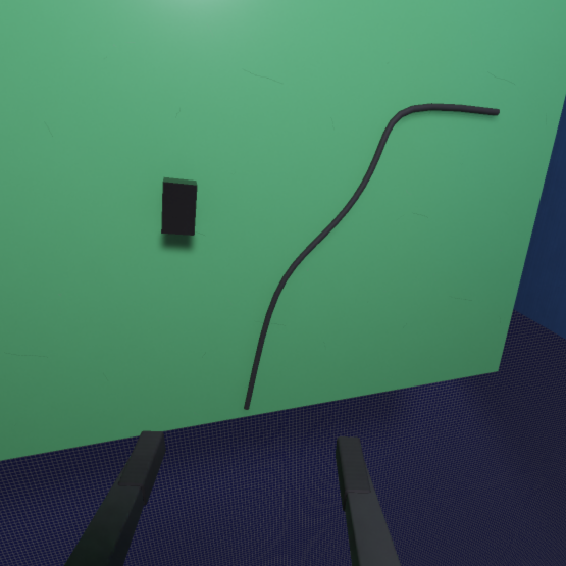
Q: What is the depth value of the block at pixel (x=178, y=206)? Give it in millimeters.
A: ~286mm
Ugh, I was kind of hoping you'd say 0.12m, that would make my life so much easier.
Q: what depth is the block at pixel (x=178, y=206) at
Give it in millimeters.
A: ~286mm
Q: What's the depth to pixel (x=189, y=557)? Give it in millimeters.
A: ~1531mm
